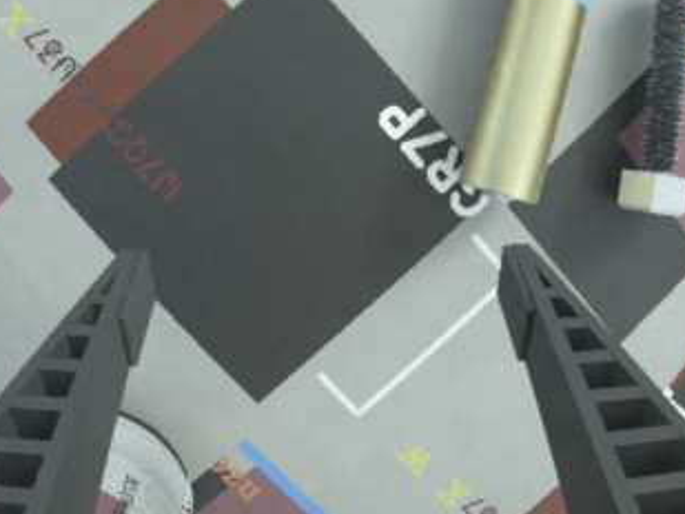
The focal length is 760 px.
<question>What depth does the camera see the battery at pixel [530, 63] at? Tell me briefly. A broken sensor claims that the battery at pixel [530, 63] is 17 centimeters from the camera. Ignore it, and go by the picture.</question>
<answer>Close to 17.3 centimeters.</answer>
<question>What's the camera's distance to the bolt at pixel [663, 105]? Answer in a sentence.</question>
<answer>The bolt at pixel [663, 105] sits about 18.6 centimeters away.</answer>
